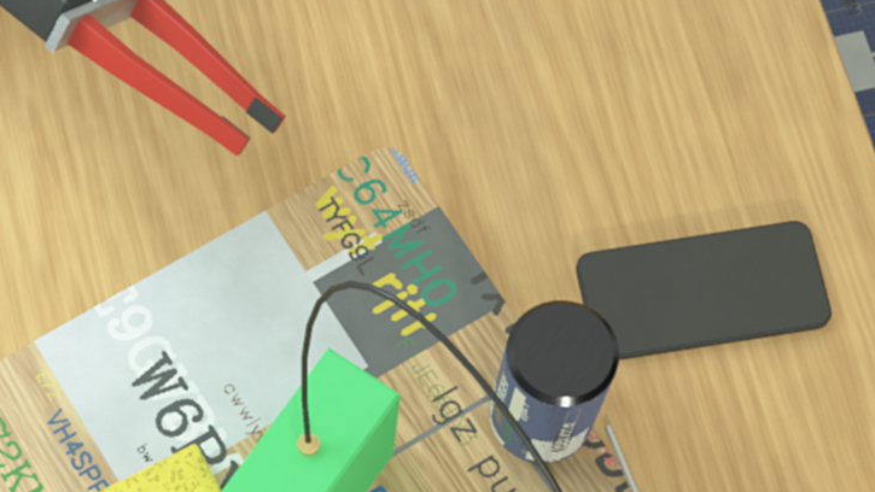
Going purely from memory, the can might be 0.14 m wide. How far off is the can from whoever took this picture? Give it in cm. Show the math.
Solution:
True size ≈ 6.3 cm
Edge pixels: (504, 356), (603, 400)
Size in the image = √((603 - 504)² + (400 - 356)²) = 108 px
Focal length ≈ 1930 px
Depth = focal length · true size / size in the image = 1930 · 6.3 / 108 = 112.6 cm
